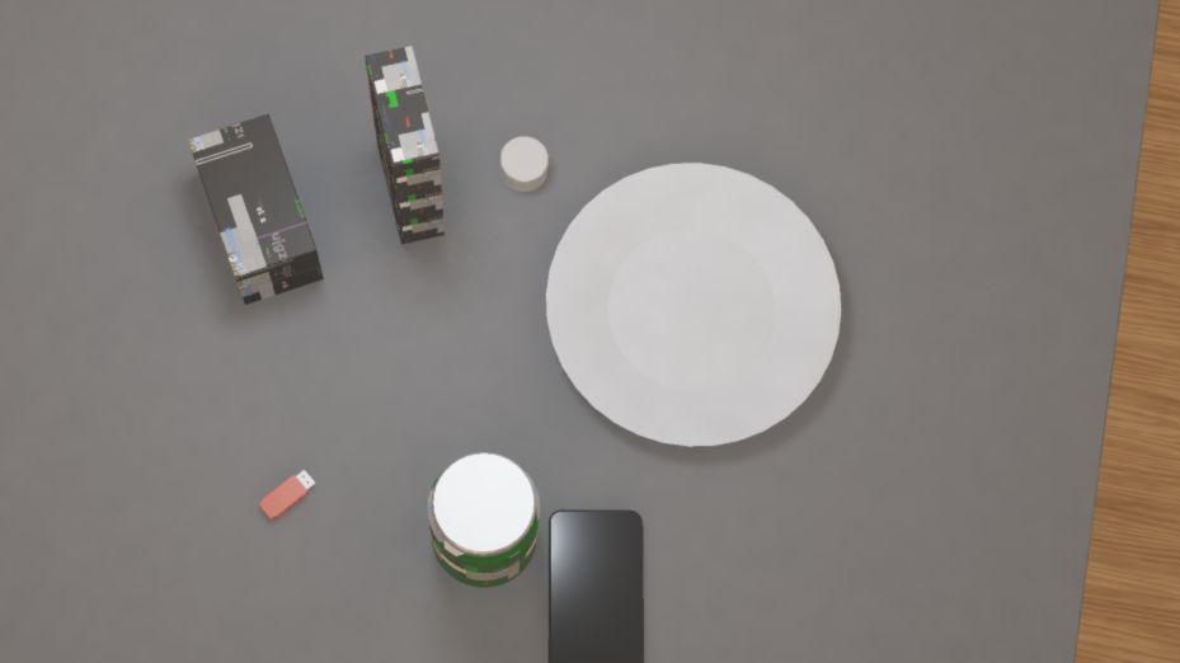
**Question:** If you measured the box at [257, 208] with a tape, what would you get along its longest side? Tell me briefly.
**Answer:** The overall length of the box at [257, 208] works out to 0.14 m.

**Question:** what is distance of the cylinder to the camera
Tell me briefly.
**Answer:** In camera coordinates, the cylinder has a depth of 1.87 m.

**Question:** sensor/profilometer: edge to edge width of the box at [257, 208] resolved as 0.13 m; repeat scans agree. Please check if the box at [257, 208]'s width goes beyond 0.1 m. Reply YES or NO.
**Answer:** YES

